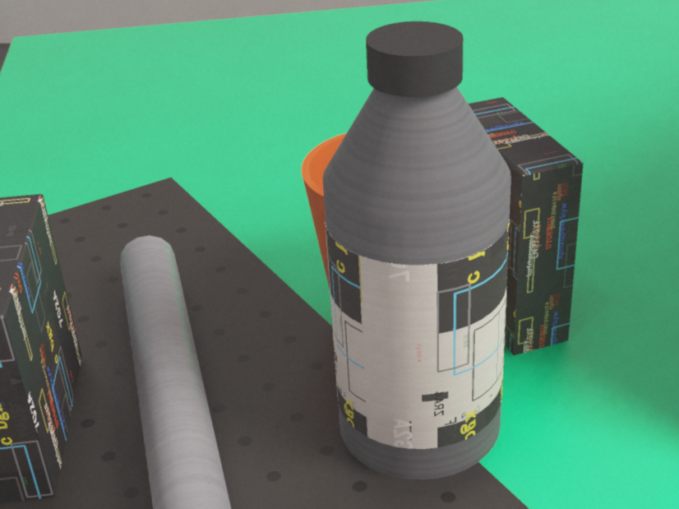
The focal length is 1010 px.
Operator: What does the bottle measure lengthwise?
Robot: 16.2 cm
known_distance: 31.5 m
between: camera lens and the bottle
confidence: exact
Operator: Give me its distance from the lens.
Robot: 31.5 m can't be right. It looks like about 31.5 cm.
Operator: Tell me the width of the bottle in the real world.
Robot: 6 cm
